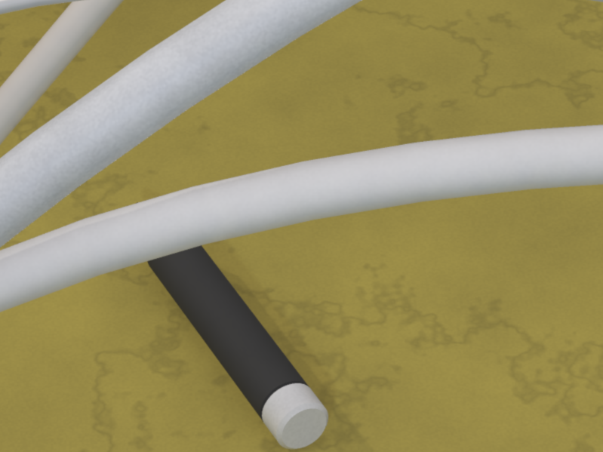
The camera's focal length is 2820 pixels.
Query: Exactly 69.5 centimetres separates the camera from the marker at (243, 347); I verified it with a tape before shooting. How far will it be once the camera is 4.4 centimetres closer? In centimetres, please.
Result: 65.1 centimetres.
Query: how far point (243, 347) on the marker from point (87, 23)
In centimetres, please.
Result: 23.9 centimetres.
